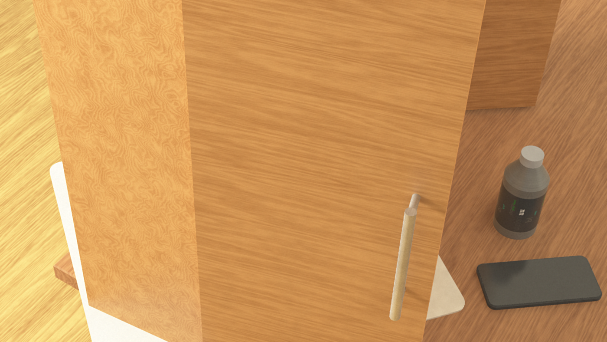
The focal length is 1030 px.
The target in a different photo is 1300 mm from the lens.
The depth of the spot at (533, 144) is 1553 mm.
